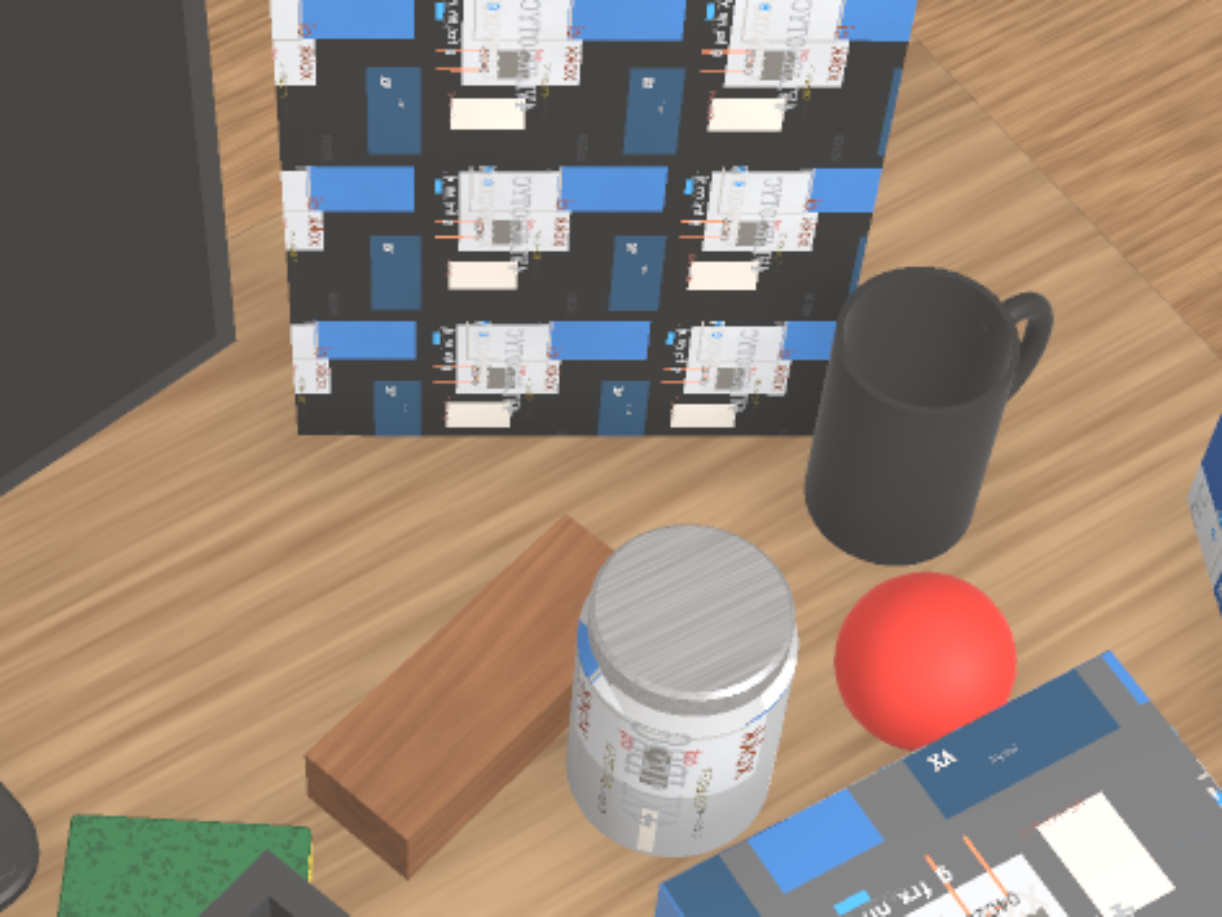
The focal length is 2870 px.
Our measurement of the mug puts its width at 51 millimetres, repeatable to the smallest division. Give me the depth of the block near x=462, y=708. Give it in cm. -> The depth is 82.9 centimetres.
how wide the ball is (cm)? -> 5 centimetres wide.
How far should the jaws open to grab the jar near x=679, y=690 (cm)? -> 5.8 centimetres wide.
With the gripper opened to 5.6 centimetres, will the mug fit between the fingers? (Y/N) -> Y
